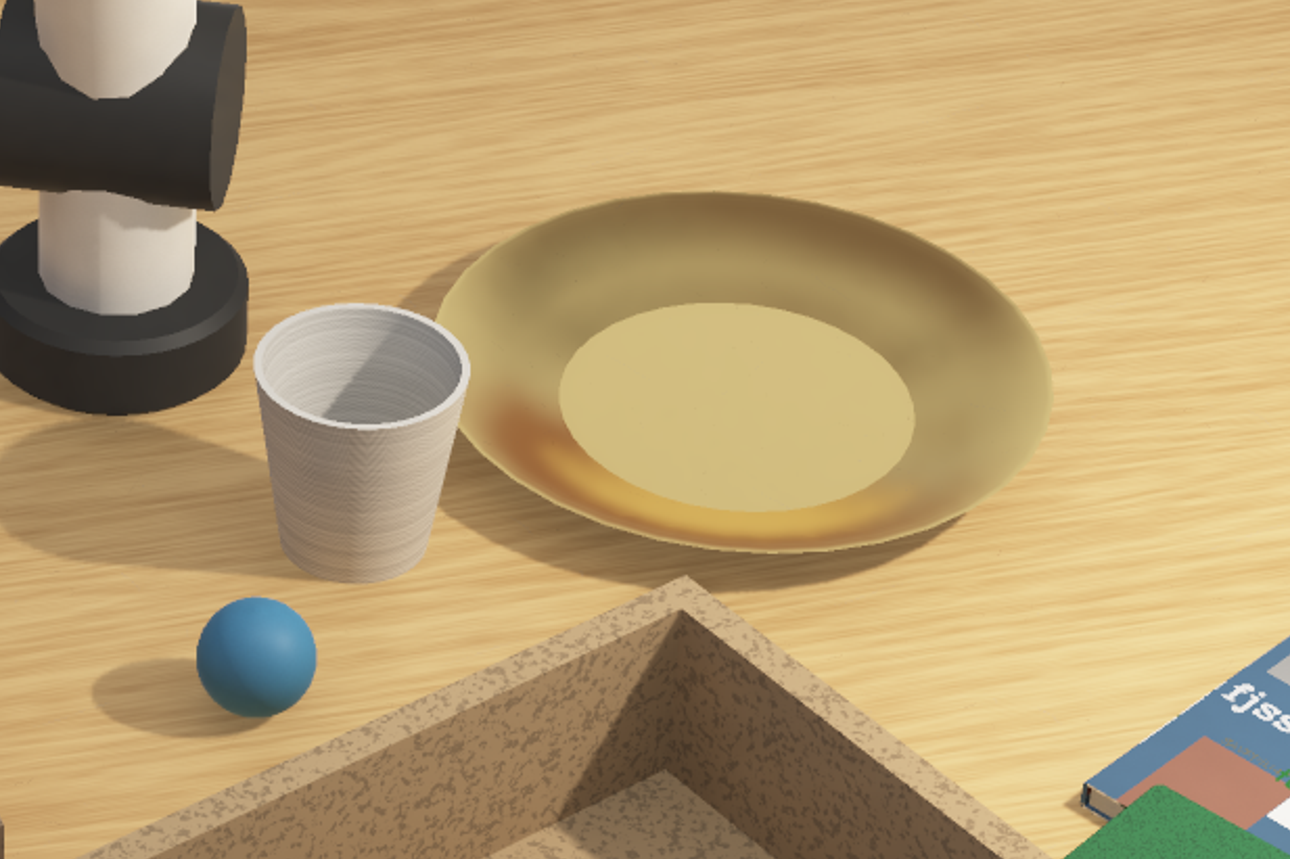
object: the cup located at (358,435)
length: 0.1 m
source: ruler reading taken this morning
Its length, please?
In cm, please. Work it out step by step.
Real span: about 10.0 cm (from the question)
No estimate is needed, so the answer is 10.0 cm.
